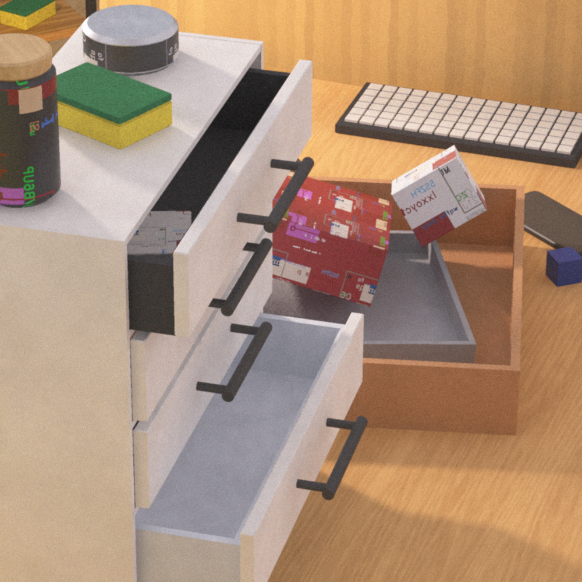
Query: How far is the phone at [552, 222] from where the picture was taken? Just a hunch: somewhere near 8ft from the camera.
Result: About 9ft.
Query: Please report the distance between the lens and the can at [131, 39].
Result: About 7ft.
